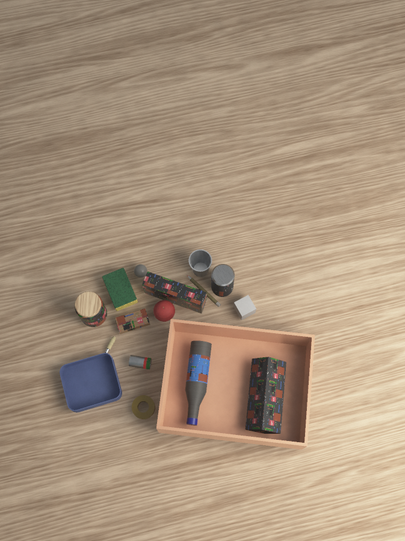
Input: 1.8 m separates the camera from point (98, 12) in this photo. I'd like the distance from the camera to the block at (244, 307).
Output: The depth is 1.53 m.
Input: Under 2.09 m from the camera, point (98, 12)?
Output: Yes
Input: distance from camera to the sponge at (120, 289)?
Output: 1.55 m.
